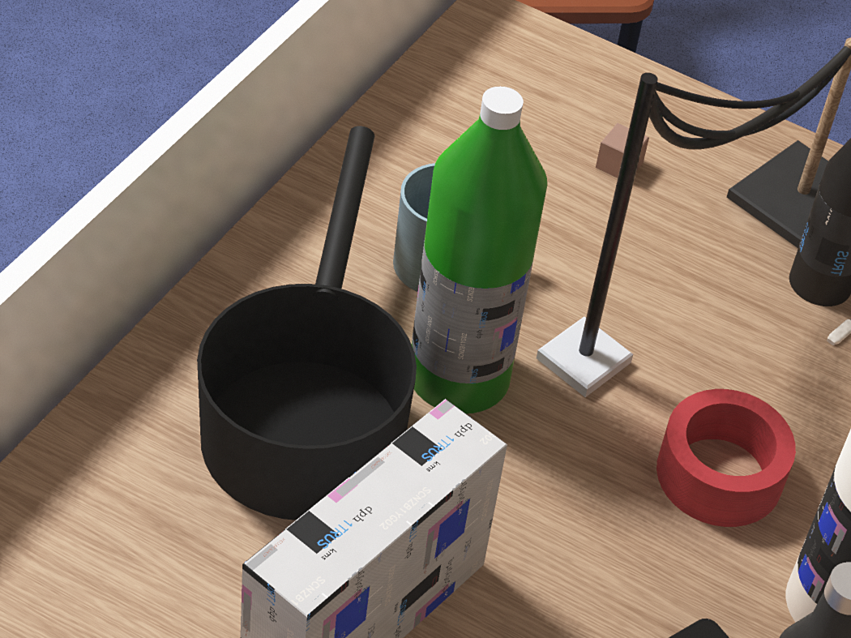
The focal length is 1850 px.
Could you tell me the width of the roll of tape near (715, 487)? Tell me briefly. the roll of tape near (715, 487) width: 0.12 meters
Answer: 0.12 meters, as you mentioned.
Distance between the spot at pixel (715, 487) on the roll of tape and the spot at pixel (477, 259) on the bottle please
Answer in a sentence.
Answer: I get 0.3 meters.
